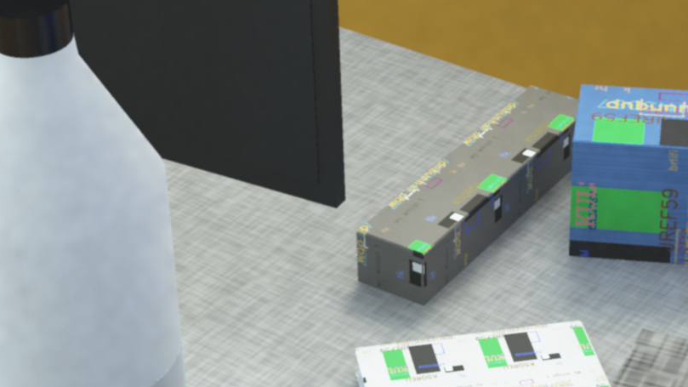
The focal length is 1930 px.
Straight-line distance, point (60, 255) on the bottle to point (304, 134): 20 cm.
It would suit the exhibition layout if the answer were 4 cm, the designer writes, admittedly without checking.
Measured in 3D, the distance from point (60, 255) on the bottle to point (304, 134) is 20 cm.
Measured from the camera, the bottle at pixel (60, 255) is 71 cm away.
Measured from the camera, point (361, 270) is 108 cm away.
